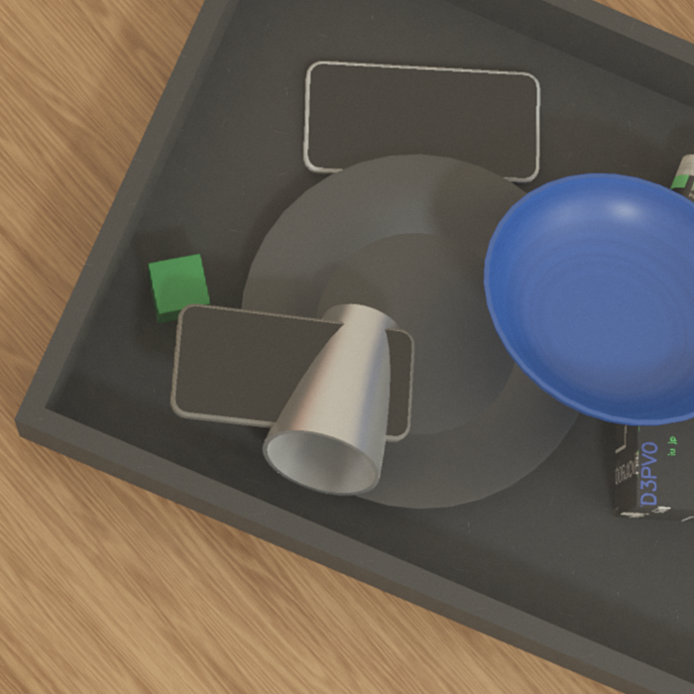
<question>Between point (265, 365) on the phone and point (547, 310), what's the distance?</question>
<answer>About 18cm, straight-line.</answer>
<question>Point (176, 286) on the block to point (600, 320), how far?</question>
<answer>27cm or so.</answer>
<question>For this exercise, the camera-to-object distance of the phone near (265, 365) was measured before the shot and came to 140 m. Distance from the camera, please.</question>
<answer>I think there's been a mix-up: it looks like 140cm, not 140 m.</answer>
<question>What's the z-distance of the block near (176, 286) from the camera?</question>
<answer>144cm.</answer>
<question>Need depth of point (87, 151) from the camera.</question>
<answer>It's roughly 148cm from the lens.</answer>
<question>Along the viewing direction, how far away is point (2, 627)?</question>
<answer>That's 142cm.</answer>
